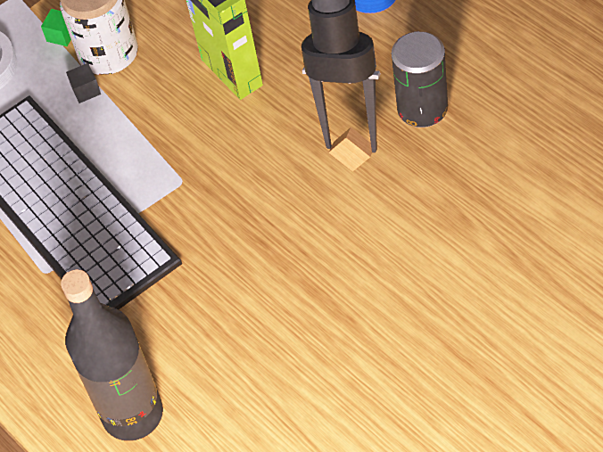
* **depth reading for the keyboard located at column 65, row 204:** 209 centimetres
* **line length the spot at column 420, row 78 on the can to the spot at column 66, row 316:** 53 centimetres
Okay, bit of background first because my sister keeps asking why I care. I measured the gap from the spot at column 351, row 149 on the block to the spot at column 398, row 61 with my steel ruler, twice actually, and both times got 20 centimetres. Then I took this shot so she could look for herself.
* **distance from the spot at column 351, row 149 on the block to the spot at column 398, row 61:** 20 centimetres
